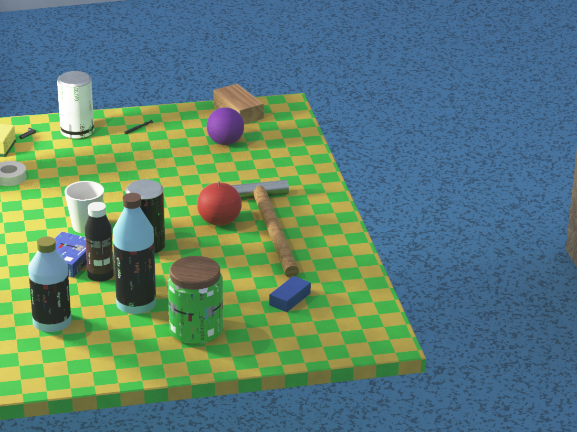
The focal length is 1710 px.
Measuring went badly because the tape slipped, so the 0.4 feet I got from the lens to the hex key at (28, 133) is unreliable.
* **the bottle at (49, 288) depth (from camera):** 9.1 feet.
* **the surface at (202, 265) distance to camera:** 9.1 feet.
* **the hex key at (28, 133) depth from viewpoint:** 11.1 feet.
